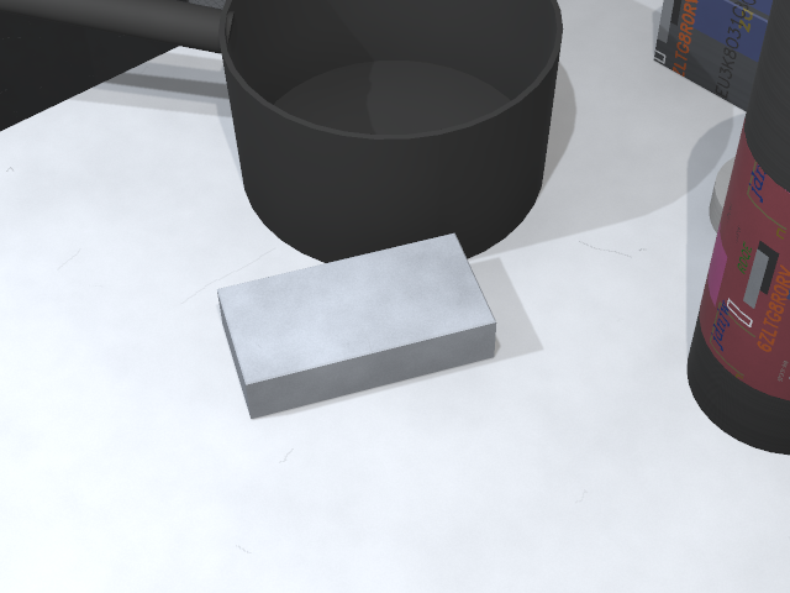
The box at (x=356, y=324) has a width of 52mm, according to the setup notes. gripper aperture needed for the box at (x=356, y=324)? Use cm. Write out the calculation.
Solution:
Real size ≈ 5.2 cm (as stated)
So the width is 5.2 cm.
